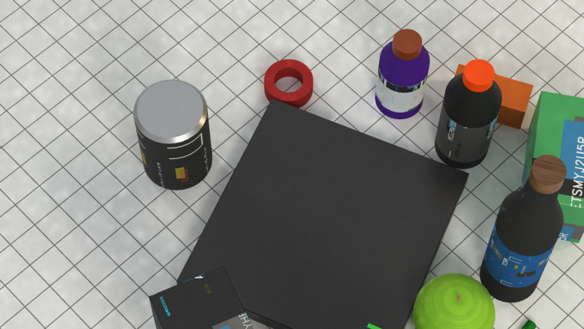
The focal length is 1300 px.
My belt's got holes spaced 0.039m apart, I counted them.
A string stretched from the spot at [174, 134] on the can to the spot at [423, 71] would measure 0.27m.
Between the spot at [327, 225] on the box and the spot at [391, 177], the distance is 0.088m.
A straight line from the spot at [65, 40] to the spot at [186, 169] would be 0.243m long.
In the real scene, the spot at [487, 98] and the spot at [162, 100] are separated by 0.324m, point to point.
